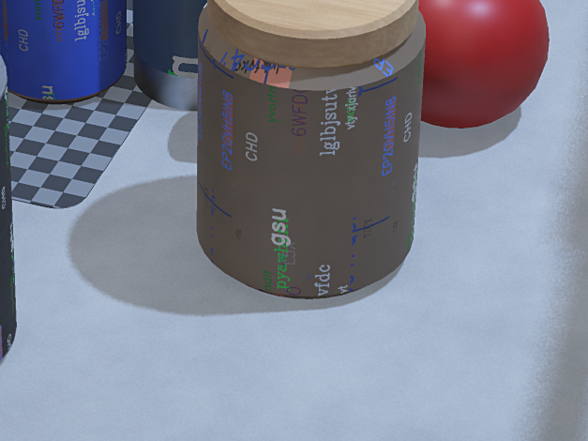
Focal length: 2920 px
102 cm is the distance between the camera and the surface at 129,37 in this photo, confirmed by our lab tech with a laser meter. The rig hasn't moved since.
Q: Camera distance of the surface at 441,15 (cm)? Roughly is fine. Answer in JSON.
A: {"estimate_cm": 95}
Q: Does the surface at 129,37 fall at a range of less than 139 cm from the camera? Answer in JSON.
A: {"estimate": true}
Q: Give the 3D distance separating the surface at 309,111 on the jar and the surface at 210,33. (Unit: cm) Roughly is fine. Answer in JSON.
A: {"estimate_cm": 4}
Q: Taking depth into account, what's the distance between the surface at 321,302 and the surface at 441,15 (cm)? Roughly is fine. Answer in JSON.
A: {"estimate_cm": 11}
